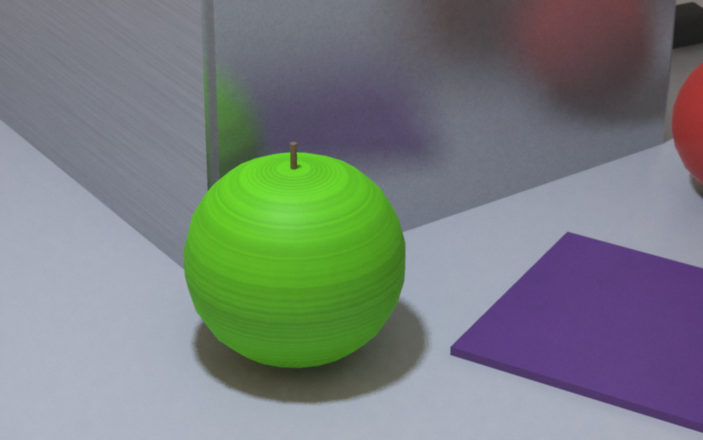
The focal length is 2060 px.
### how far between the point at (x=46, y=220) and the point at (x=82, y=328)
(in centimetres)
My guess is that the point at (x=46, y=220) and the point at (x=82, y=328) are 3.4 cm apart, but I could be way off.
~9.1 cm.

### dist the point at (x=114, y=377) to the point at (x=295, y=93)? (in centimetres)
~13.2 cm.

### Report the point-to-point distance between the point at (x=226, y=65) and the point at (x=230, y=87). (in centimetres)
~1 cm.

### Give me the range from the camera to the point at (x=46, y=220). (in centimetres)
~88.3 cm.

